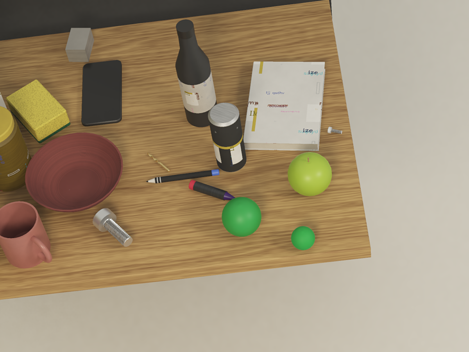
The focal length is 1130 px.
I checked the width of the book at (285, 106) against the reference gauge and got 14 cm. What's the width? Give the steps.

True span: about 14.0 cm (from the question)
Answer: 14.0 cm
